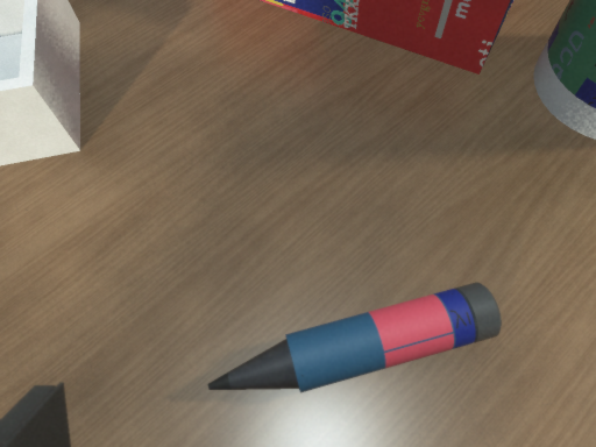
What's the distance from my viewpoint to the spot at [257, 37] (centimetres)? 23.7 cm
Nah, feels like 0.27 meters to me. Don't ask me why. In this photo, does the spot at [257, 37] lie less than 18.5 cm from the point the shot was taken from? nope
